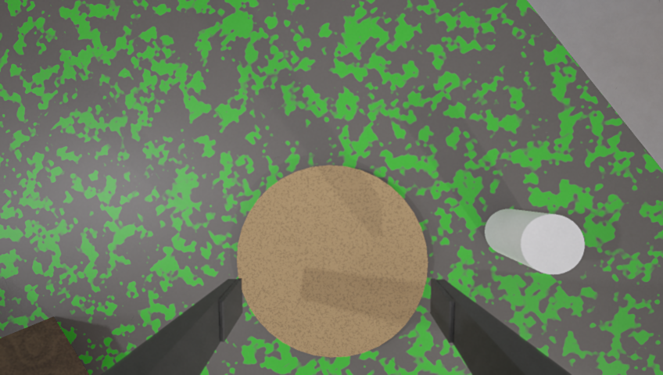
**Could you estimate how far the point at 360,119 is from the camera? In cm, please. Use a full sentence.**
The camera is separated from the point at 360,119 by 16.8 cm.

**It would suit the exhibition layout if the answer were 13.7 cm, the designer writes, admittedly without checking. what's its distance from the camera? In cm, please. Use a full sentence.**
The point at 360,119 sits 16.8 cm from the camera.

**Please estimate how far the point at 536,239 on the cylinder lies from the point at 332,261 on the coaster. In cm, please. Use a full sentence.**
From the point at 536,239 on the cylinder to the point at 332,261 on the coaster it is 9.1 cm.

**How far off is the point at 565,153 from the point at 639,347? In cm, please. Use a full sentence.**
The Euclidean distance from the point at 639,347 to the point at 565,153 measures 10.1 cm.

